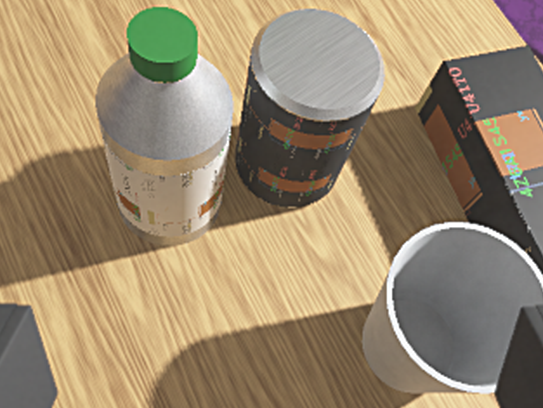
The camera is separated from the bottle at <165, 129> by 28 cm.
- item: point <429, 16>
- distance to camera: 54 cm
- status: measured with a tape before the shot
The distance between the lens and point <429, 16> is 54 cm.
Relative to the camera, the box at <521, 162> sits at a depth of 41 cm.
